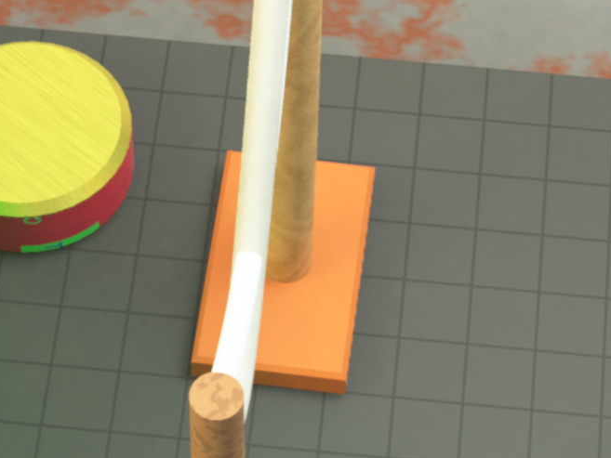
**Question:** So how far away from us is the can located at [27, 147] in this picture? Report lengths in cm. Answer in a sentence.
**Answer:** I'd say 114 centimeters.

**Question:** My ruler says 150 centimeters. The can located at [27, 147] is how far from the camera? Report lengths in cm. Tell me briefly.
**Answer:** 150 centimeters, as you mentioned.

